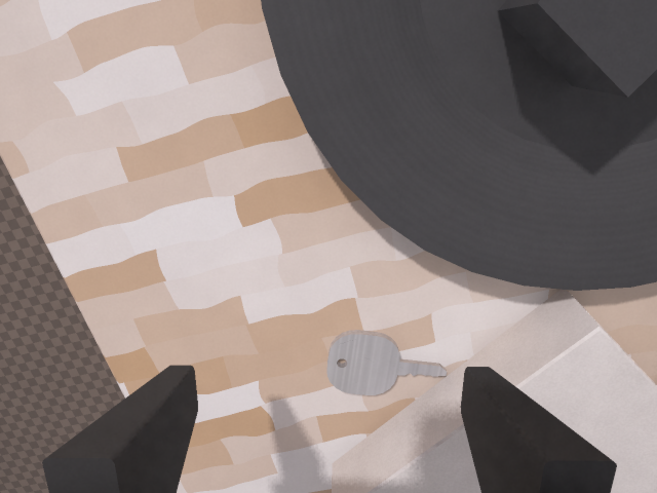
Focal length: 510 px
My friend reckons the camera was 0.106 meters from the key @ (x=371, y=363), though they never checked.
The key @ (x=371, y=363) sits 0.194 meters from the camera.
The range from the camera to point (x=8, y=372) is 0.985 meters.
